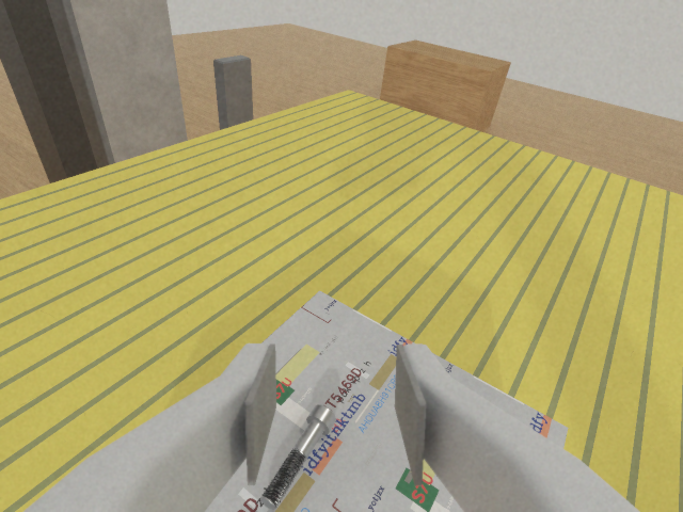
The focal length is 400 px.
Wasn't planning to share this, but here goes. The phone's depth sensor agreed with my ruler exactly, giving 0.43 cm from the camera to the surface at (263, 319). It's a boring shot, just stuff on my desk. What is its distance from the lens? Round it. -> 0.43 cm can't be right. It looks like about 34 cm.
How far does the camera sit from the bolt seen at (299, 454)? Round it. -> 17 cm
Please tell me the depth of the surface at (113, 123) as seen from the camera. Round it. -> 107 cm
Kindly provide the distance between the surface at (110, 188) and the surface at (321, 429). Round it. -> 42 cm
